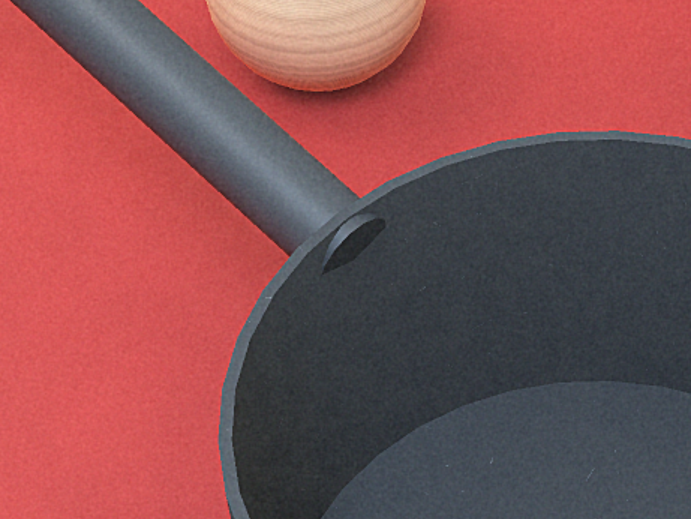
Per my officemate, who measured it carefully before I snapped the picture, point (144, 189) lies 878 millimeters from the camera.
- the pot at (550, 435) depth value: 786 millimeters.
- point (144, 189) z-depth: 878 millimeters.
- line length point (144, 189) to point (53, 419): 105 millimeters.
